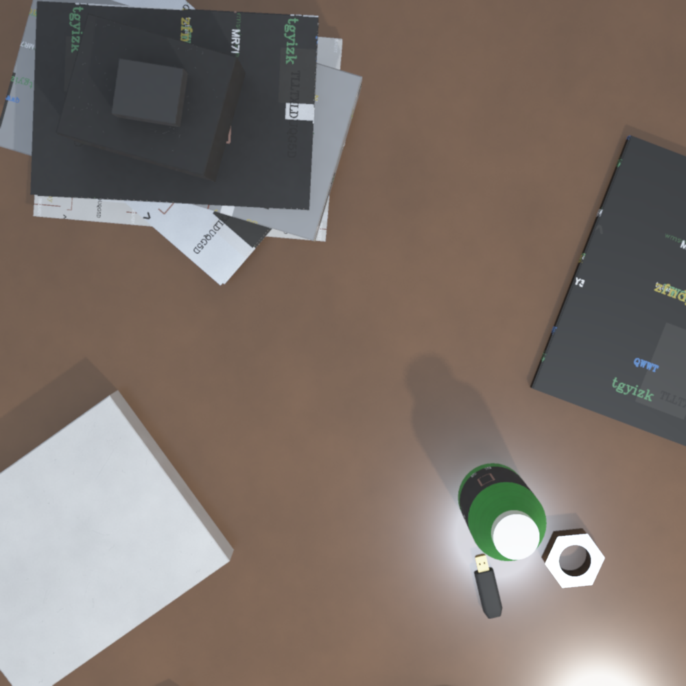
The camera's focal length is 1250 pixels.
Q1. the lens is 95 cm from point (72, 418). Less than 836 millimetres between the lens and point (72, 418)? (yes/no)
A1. No

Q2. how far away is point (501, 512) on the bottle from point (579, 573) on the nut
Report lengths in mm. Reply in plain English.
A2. As the crow flies, point (579, 573) on the nut to point (501, 512) on the bottle is 141 millimetres.

